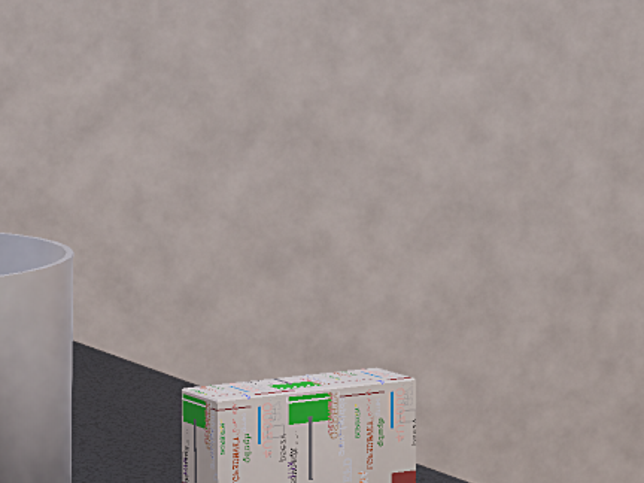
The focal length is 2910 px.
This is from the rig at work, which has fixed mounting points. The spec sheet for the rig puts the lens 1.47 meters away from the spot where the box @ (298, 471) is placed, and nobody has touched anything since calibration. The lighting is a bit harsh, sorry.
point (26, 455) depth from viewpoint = 1.539 meters
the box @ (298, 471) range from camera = 1.47 meters
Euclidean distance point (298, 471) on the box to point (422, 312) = 4.269 meters
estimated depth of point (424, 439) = 5.768 meters
